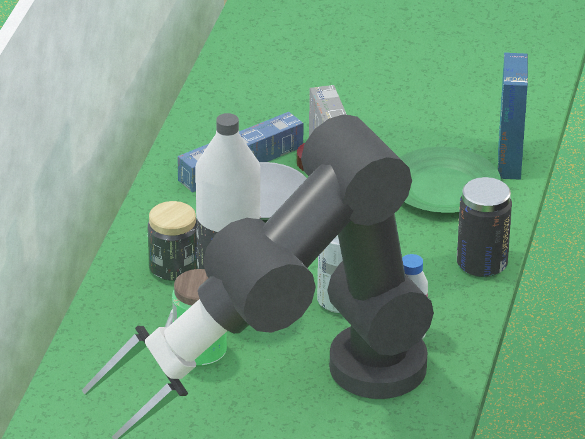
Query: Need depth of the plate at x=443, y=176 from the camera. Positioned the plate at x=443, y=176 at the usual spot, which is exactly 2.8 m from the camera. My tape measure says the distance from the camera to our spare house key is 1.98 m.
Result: The plate at x=443, y=176 sits 2.8 m from the camera.
